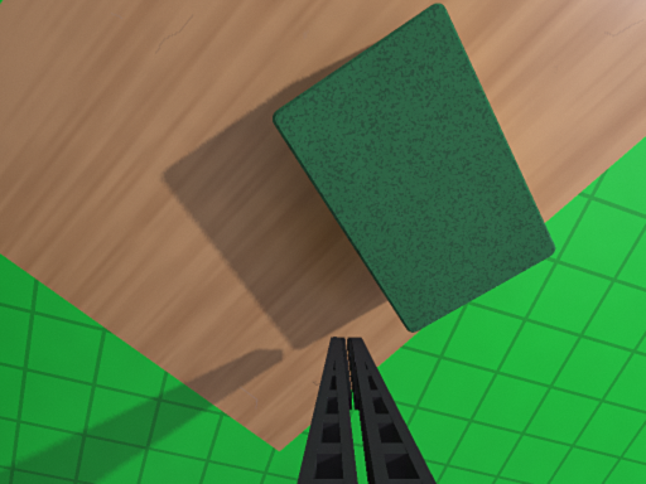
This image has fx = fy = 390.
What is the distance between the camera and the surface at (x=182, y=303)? It's about 17.4 centimetres away.
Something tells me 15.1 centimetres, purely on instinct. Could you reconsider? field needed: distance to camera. That's 17.4 centimetres.
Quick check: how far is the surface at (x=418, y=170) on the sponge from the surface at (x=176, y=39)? Close to 9.9 centimetres.
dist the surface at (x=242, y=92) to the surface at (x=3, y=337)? It's about 15.3 centimetres.
